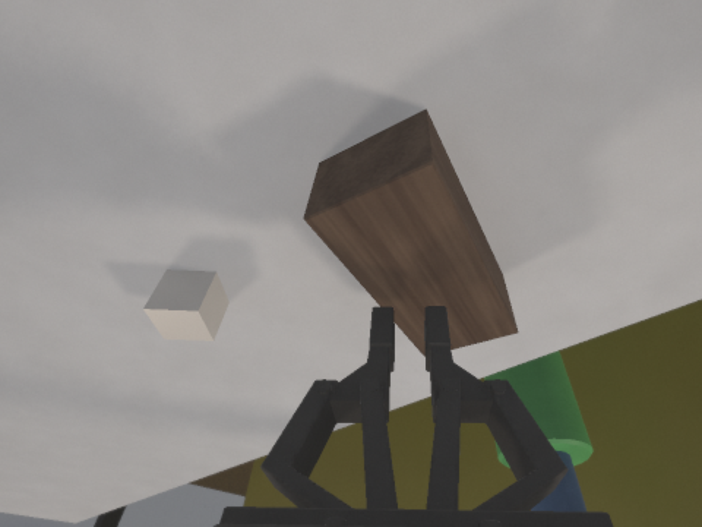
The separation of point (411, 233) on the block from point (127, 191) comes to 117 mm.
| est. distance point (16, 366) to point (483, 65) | 338 mm |
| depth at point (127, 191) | 160 mm |
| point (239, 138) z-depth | 137 mm |
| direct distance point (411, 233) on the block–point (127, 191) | 117 mm |
